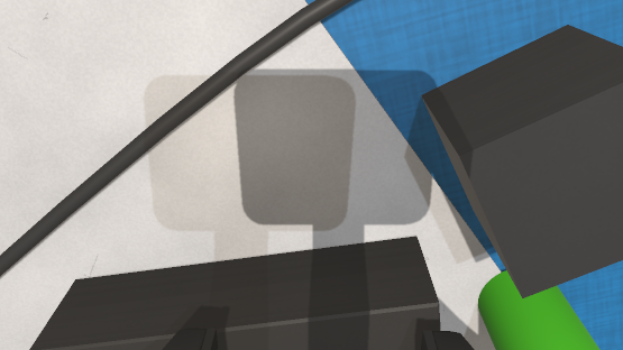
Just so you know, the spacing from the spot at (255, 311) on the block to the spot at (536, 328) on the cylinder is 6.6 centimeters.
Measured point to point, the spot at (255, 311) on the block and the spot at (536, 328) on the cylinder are 6.6 centimeters apart.
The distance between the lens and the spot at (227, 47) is 11.7 centimeters.
